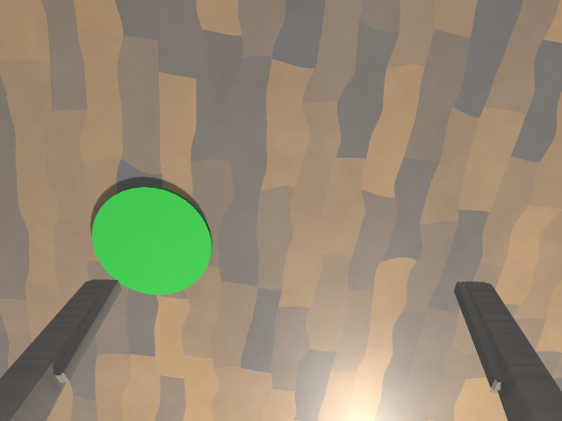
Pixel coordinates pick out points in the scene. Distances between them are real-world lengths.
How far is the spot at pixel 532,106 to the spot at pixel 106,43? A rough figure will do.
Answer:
0.29 meters.
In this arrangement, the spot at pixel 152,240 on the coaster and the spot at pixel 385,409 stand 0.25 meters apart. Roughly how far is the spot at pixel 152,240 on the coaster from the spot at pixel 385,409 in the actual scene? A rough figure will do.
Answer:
0.25 meters.
